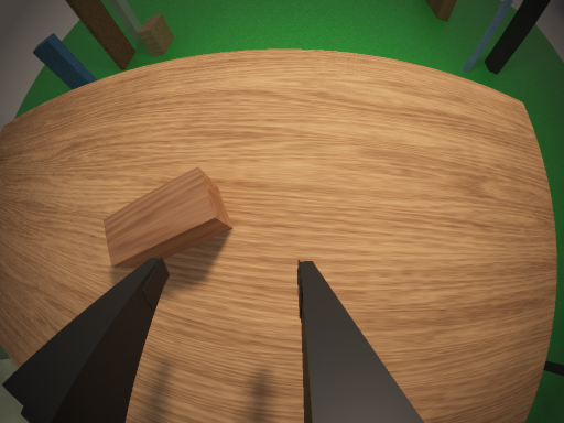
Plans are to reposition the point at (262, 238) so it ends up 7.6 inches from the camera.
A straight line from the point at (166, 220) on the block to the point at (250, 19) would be 85.2 inches long.
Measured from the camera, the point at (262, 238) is 7.2 inches away.
